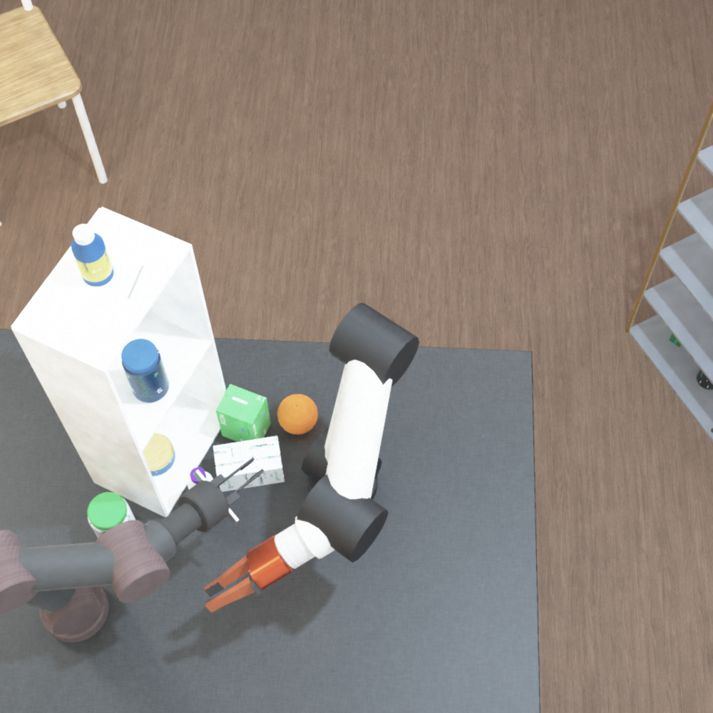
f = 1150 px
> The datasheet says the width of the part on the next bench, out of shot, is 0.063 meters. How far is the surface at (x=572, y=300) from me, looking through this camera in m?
3.65
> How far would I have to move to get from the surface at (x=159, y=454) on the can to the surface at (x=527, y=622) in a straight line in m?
0.8
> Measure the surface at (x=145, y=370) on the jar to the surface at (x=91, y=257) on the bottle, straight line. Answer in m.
0.28
